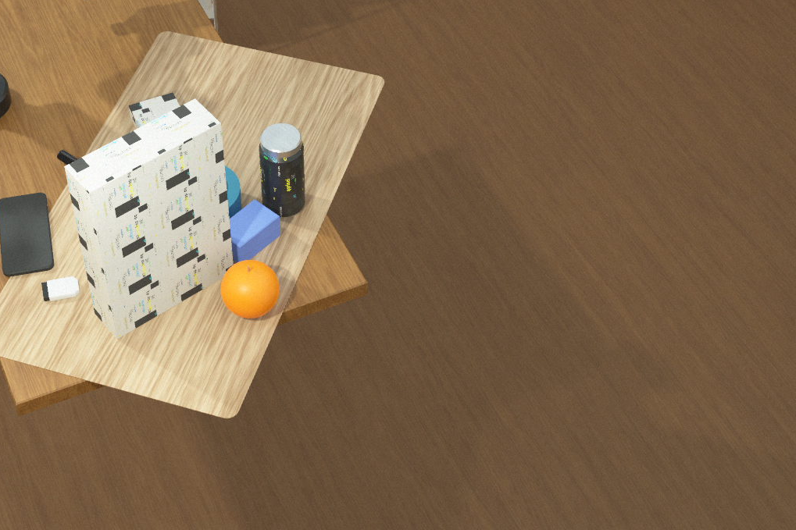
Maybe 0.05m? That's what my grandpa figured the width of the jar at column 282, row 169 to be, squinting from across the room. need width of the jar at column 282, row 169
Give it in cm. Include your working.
Distance from the camera ≈ 202.7 cm
Edge pixels: (260, 170), (304, 169)
Size in the image = √((304 - 260)² + (170 - 169)²) = 44 px
Focal length ≈ 1460 px
Actual size = distance from the camera · size in the image / focal length = 202.7 · 44 / 1460 = 6.1 cm
